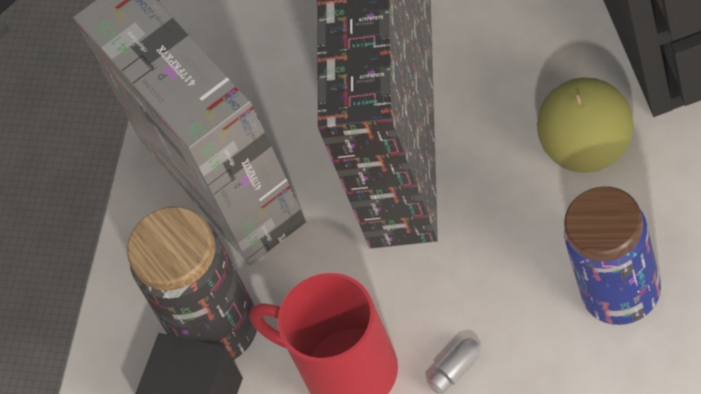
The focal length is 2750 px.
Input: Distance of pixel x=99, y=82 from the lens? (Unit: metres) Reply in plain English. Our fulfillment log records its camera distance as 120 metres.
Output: About 3.13 metres, going by the photo. Is 120 metres a typo?
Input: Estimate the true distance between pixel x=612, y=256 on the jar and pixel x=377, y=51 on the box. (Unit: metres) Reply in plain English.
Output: ~0.24 metres
